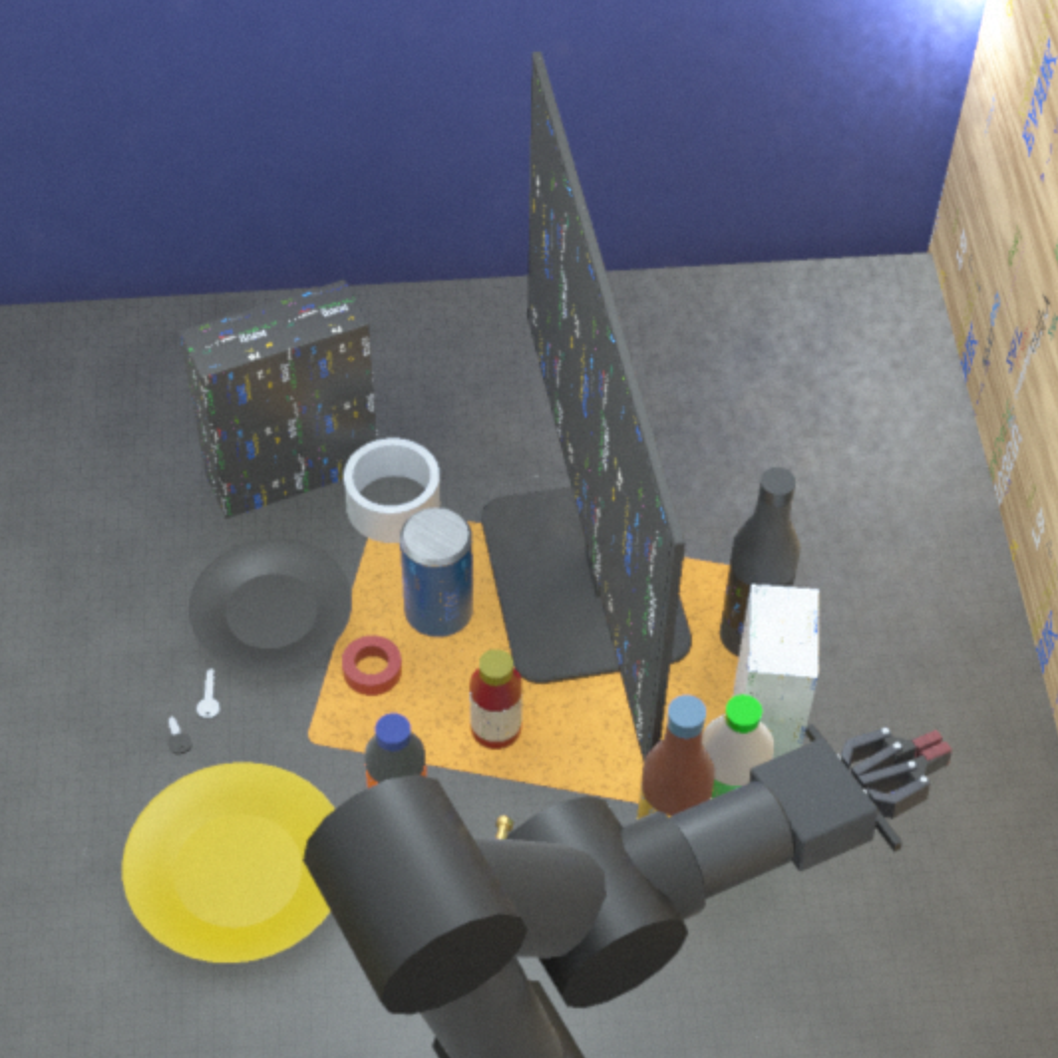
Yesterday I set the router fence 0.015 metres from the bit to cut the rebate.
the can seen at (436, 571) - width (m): 0.06
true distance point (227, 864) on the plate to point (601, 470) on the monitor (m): 0.47
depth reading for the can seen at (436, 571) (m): 1.89
